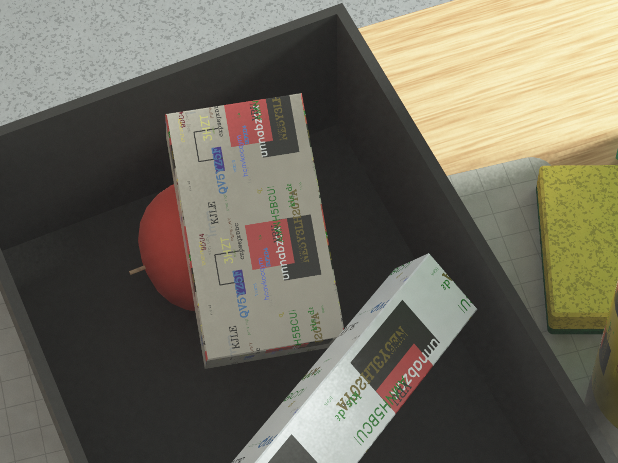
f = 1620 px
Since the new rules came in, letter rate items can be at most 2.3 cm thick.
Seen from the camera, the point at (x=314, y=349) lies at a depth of 95.5 cm.
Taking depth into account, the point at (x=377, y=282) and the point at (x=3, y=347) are 24.2 cm apart.
